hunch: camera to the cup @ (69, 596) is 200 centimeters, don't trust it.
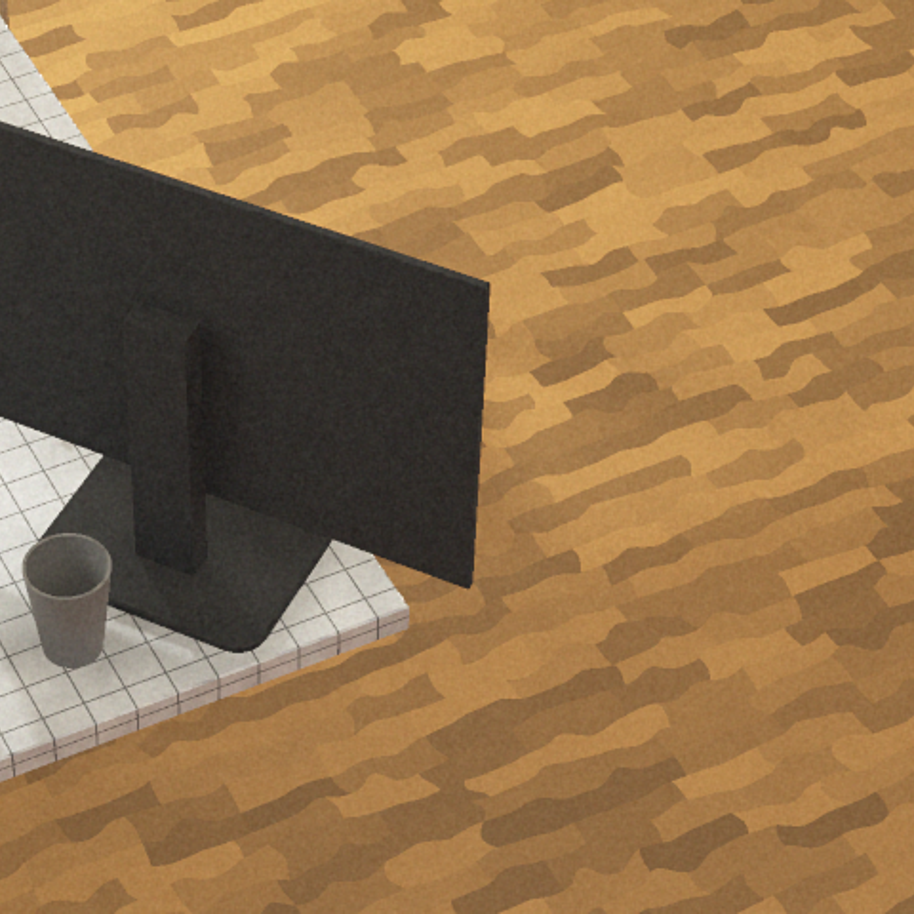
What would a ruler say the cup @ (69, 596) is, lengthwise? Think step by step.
Depth: about 251.6 cm
Edges: (66, 534), (66, 667)
Size in pixels = 667 - 534 = 133 px
Focal length: about 3100 px
True size = depth * size in pixels / focal length = 251.6 * 133 / 3100 = 10.8 cm
